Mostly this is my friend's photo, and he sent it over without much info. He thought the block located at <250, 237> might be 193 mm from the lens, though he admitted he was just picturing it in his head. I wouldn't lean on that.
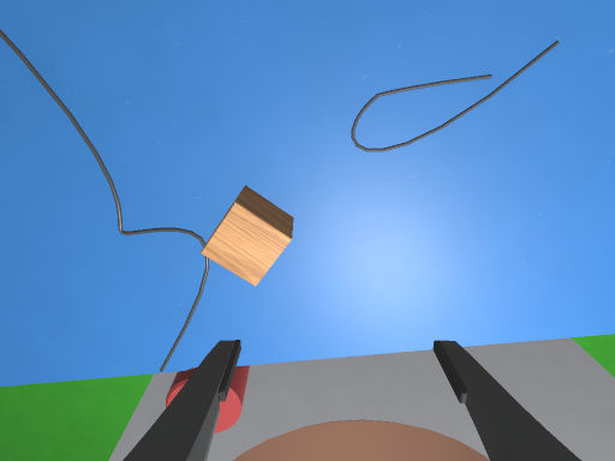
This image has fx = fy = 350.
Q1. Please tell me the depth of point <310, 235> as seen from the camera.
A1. About 359 mm.

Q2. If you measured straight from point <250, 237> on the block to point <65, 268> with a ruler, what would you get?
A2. About 221 mm.

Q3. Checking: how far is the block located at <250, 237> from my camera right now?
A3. About 298 mm.

